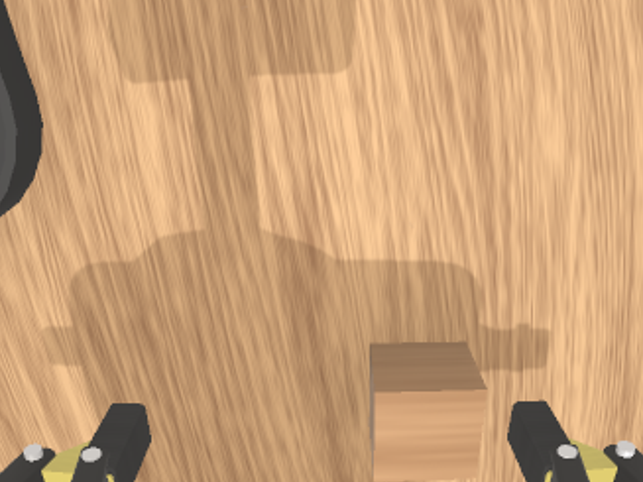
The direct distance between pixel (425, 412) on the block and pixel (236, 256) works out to 7 cm.
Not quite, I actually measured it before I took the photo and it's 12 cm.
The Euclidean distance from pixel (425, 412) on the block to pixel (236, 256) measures 12 cm.
